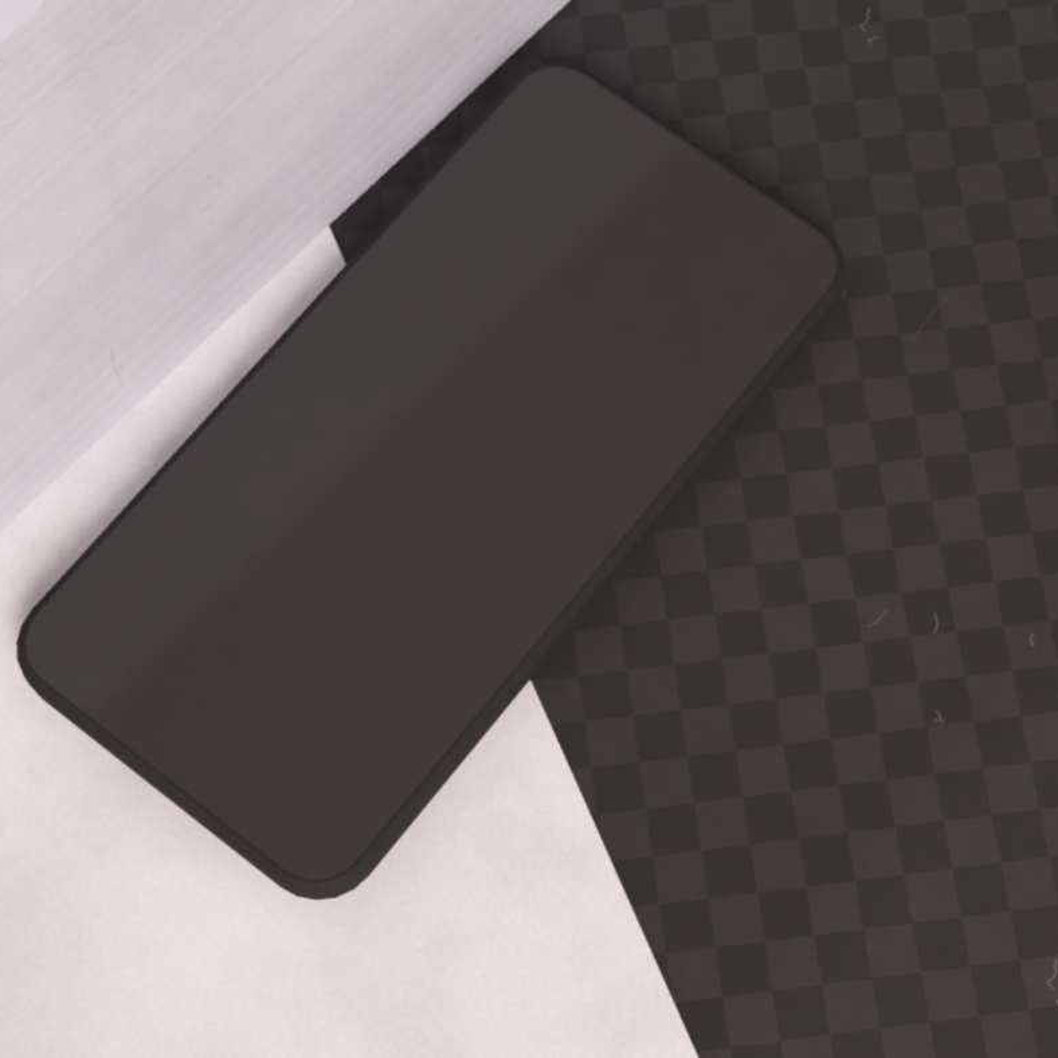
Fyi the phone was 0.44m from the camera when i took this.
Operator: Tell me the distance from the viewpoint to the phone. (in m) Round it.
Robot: 0.44m.
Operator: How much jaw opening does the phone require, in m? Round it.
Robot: 0.08m.
